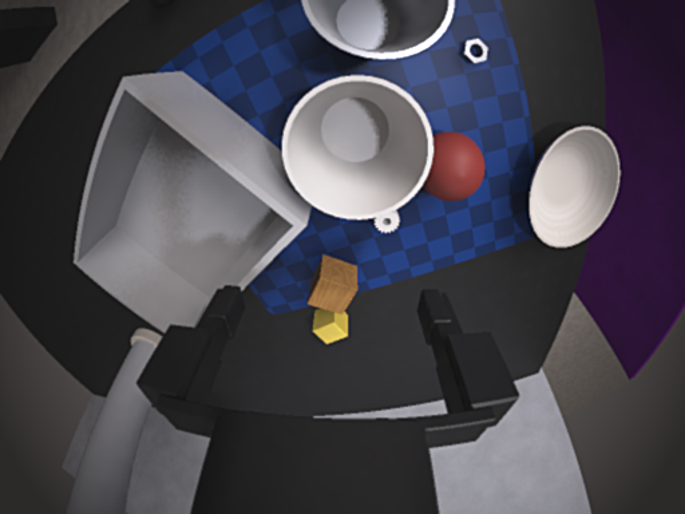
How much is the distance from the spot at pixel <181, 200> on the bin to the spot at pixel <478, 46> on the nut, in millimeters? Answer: 311 millimeters
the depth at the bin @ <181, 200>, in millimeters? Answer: 254 millimeters
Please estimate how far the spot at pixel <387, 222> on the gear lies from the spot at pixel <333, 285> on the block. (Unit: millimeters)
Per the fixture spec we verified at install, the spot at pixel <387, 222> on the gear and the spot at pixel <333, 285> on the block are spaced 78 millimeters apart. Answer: 78 millimeters
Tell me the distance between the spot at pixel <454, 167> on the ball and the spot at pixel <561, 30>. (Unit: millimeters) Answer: 198 millimeters
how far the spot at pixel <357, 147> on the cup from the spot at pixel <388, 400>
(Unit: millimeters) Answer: 462 millimeters
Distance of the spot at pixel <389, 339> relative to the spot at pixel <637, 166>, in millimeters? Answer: 558 millimeters
